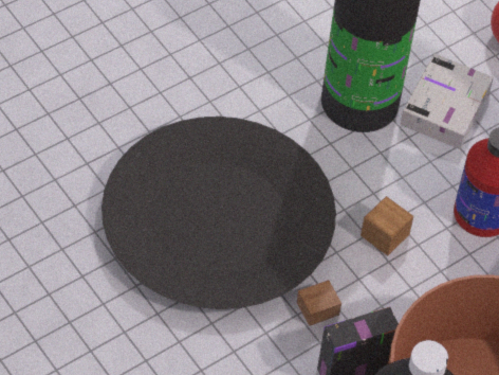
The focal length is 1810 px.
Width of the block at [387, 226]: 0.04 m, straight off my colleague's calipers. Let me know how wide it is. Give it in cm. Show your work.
Actual size = 4.0 cm, as given
So the width is 4.0 cm.
